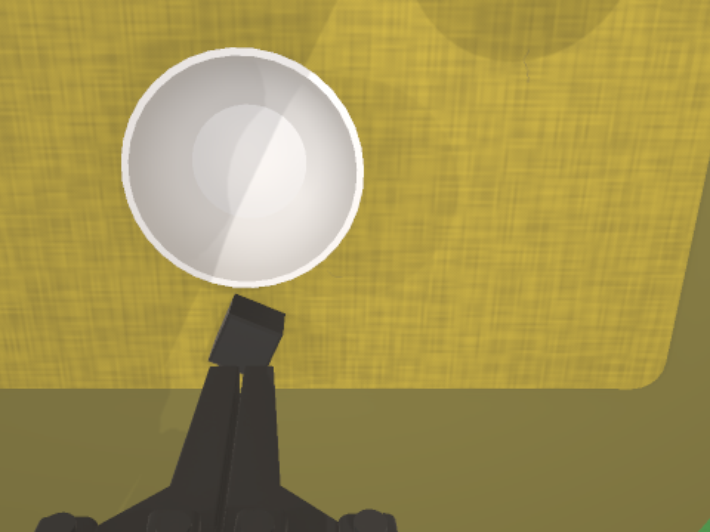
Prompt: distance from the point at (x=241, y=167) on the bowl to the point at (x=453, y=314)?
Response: Around 13 cm

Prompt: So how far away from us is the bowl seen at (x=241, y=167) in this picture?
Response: Around 29.3 cm

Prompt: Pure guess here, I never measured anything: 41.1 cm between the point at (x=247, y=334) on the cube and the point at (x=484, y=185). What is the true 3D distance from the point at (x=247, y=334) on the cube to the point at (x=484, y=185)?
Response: Around 13.3 cm

